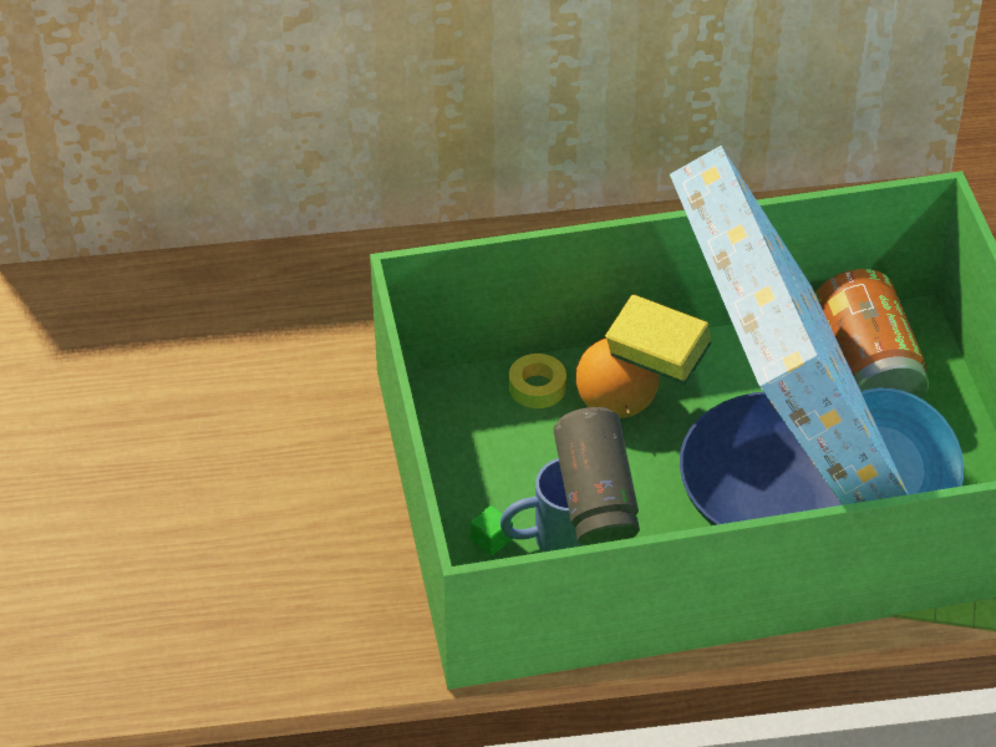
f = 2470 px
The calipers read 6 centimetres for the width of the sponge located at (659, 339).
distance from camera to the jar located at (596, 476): 218 centimetres
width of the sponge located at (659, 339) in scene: 6 centimetres
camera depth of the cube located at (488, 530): 227 centimetres
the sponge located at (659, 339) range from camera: 231 centimetres
